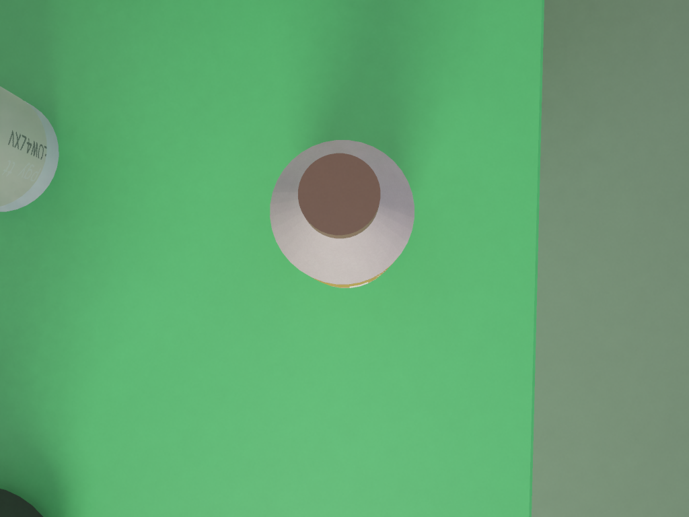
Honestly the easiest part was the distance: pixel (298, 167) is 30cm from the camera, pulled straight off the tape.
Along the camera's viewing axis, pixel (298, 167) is 30cm out.
